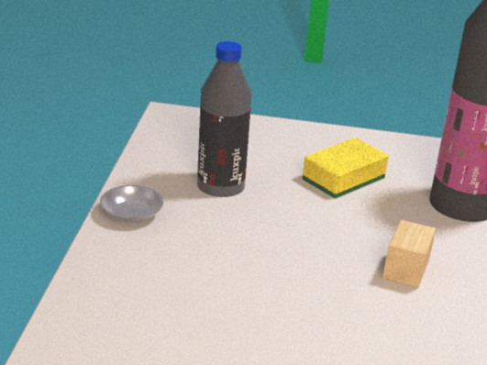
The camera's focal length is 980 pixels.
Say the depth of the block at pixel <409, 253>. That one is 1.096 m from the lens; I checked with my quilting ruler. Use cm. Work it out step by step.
Distance ≈ 109.6 cm (from the question)
There's nothing to calculate: the depth is 109.6 cm.
